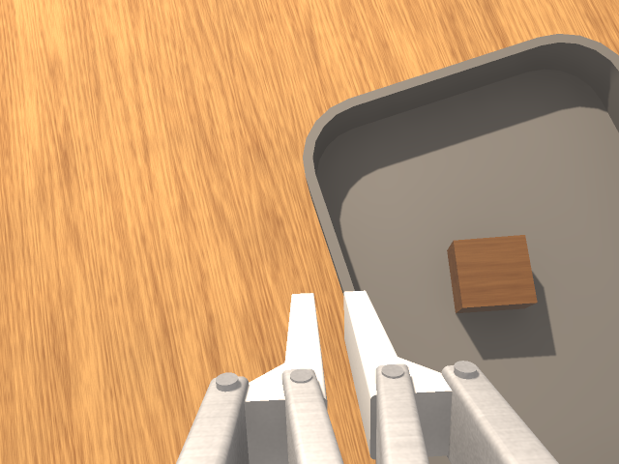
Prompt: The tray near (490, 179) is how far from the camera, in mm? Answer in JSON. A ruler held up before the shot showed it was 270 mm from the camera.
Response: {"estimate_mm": 270}

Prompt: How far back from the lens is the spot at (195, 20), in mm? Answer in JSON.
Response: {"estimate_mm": 317}

